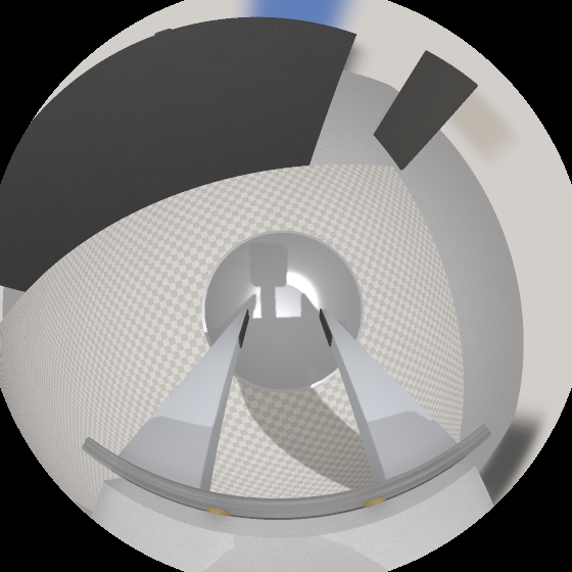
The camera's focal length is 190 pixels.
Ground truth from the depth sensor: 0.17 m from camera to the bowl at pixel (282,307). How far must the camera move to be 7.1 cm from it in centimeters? 9.9 cm
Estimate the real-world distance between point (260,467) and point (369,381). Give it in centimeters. roughly 19.5 cm
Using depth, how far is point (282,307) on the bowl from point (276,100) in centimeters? roughly 43.8 cm
